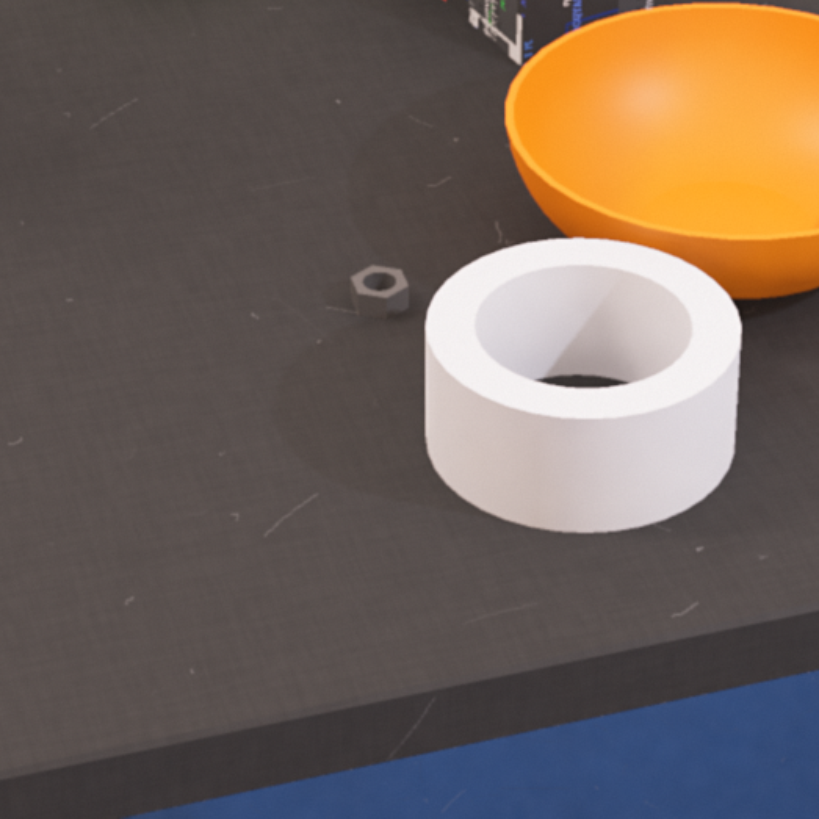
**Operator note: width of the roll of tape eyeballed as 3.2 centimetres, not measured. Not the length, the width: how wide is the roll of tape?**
10.6 centimetres

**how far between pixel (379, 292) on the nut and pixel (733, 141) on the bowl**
17.5 centimetres

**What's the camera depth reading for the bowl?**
137.5 centimetres

